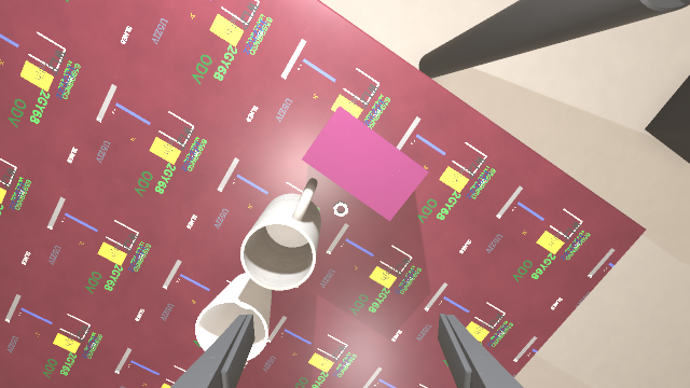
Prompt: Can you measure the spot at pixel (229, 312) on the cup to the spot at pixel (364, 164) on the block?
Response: approx. 0.263 m

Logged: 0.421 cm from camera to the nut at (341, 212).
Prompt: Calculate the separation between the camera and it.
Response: About 0.421 m, going by the photo. Is 0.421 cm a typo?

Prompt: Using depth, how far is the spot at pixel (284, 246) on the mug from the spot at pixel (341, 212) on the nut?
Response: approx. 0.083 m

